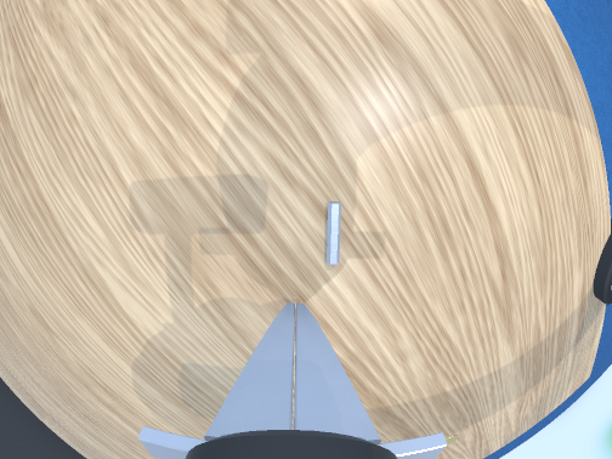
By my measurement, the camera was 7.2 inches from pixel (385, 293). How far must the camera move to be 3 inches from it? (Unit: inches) That comes to 4.2 inches.
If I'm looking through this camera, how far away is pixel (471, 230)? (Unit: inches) Depth: 6.7 inches.
